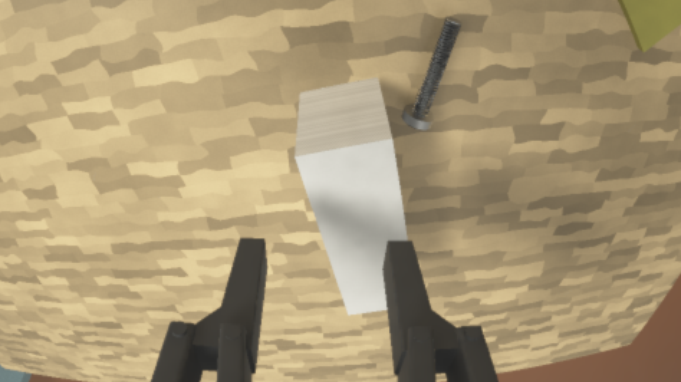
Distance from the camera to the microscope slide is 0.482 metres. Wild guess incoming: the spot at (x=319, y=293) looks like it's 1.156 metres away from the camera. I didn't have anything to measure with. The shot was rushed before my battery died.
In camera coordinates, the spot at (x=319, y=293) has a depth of 0.309 metres.
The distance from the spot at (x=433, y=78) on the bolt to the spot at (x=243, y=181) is 0.116 metres.
